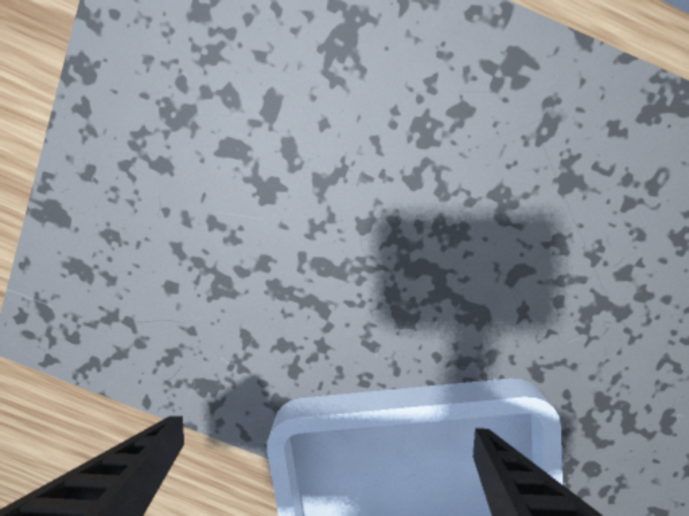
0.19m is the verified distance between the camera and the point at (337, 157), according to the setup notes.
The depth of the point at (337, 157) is 0.19m.
